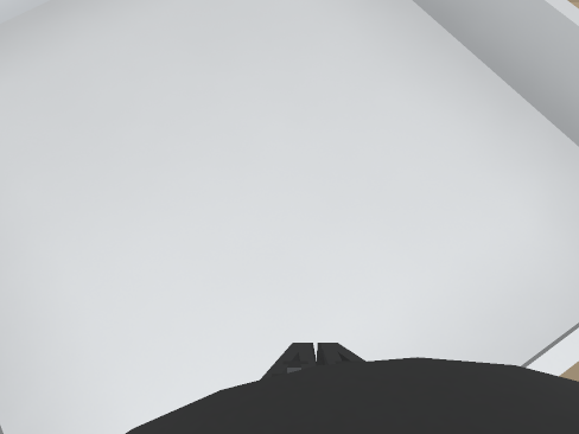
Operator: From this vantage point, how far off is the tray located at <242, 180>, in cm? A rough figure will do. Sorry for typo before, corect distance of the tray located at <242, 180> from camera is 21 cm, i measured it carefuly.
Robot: 21
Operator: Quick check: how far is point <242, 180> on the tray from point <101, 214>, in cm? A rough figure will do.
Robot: 5
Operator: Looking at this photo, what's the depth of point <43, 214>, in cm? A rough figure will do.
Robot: 21
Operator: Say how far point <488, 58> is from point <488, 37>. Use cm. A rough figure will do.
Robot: 1
